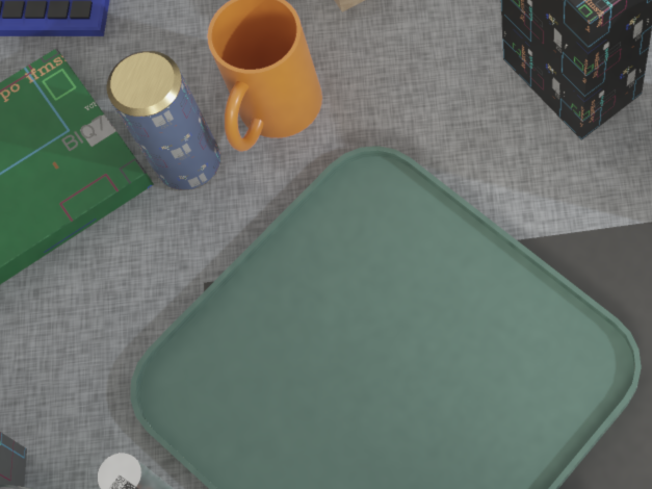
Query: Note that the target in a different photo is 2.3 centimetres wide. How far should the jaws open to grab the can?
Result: The width across the can works out to 5 centimetres.
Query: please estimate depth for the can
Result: The can has a depth from the camera of 91.9 centimetres.
